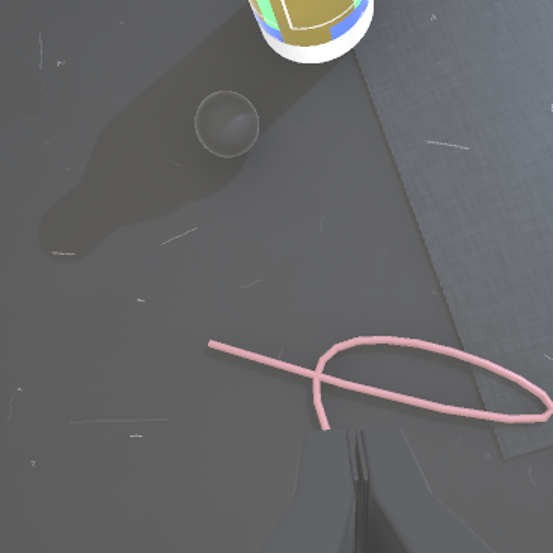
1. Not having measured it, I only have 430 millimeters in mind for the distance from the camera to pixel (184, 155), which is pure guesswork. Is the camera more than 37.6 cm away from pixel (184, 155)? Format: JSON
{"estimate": false}
